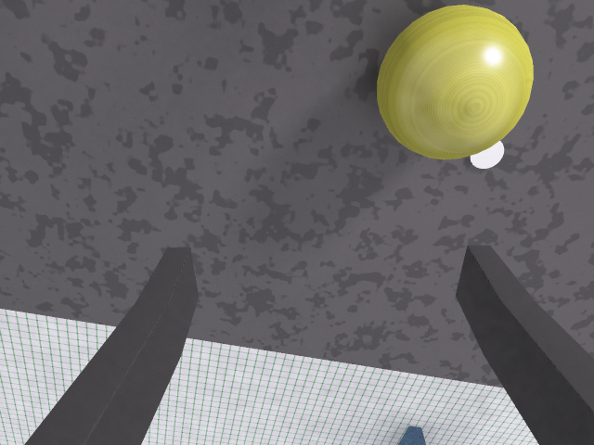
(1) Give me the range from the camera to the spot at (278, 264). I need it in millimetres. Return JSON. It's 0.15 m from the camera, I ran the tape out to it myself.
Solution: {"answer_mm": 150}
